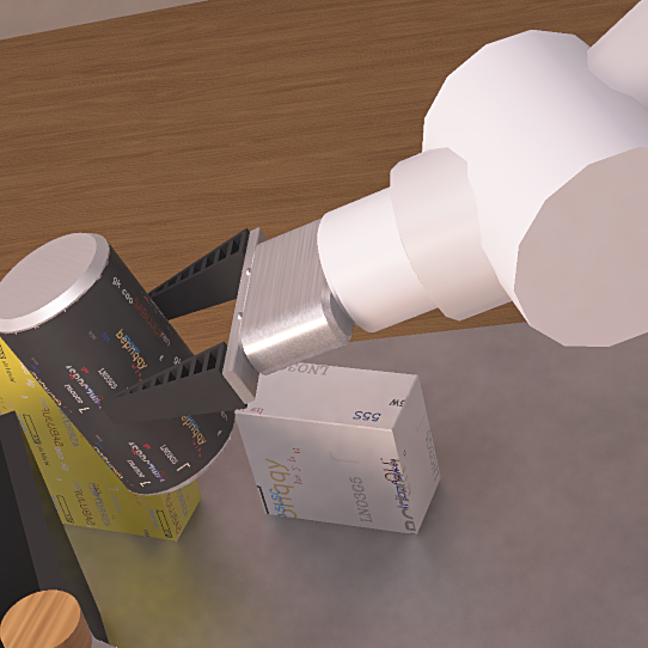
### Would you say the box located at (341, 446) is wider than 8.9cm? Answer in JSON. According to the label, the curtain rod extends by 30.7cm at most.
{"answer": true}

